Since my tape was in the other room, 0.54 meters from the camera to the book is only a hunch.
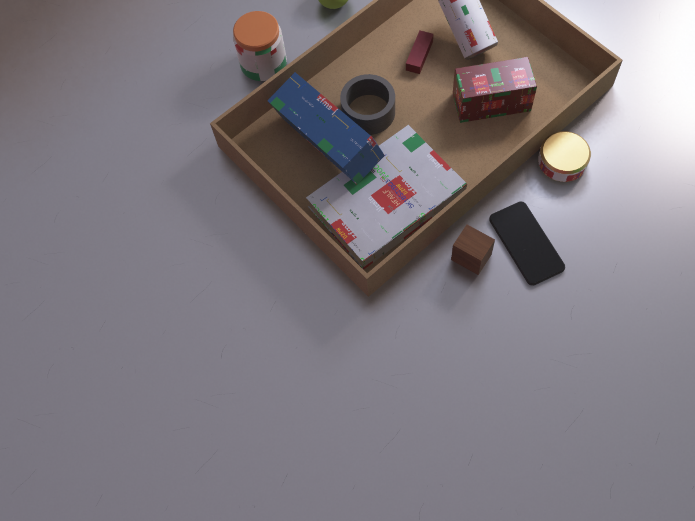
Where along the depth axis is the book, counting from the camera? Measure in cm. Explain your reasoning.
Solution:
Actual size ≈ 23.1 cm
Opposite edges: (333, 234), (438, 155)
Apparent size = √((438 − 333)² + (234 − 155)²) = 131 px
Focal length ≈ 870 px
Depth = focal length × actual size / apparent size = 870 × 23.1 / 131 = 153.4 cm
